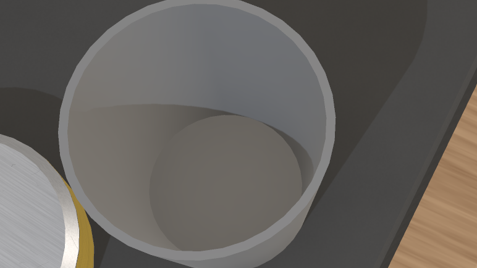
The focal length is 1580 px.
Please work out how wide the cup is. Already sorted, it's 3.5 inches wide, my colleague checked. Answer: In reality, the cup is 3.5 inches wide.
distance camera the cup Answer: Along the camera's viewing axis, the cup is 23.3 inches out.
